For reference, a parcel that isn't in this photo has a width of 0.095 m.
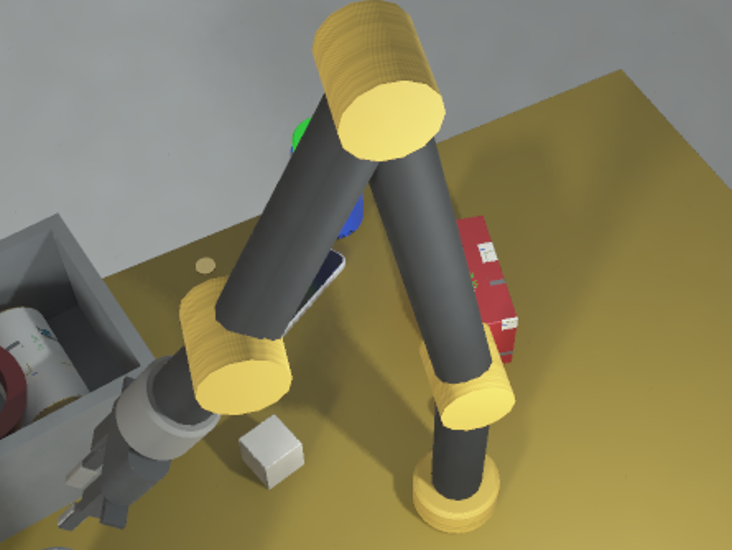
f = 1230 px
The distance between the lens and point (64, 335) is 1.167 m.
